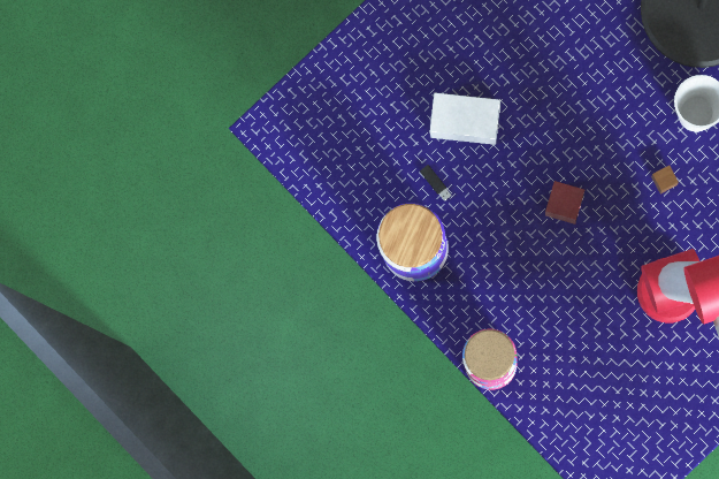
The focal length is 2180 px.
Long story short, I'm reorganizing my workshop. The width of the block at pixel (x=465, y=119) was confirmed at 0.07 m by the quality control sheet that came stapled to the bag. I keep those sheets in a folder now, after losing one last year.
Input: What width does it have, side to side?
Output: It's 0.07 m, as stated.
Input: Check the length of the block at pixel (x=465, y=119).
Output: It's 0.11 m long.
